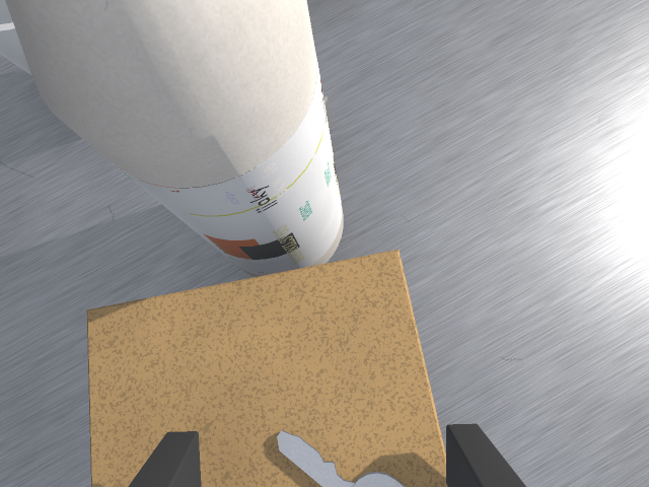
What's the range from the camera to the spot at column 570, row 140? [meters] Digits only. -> 0.225
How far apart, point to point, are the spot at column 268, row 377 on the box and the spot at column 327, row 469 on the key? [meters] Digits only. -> 0.033
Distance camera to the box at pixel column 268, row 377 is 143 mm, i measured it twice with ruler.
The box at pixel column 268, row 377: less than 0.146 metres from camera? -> yes
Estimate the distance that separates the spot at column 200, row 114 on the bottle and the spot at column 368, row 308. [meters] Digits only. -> 0.085
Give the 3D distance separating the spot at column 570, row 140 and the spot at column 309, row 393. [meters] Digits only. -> 0.17
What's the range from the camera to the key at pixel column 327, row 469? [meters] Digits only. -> 0.132
